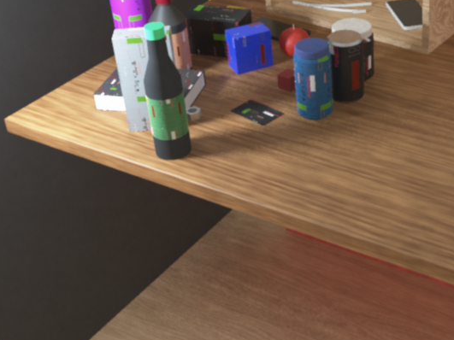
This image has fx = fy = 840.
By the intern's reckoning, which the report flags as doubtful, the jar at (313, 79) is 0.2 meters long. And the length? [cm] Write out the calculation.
Distance ≈ 147.2 cm
Edges: (310, 38), (316, 118)
Apparent span = √((316 - 310)² + (118 - 38)²) = 80 px
Actual span = distance · apparent span / focal length = 147.2 · 80 / 840 = 14.0 cm
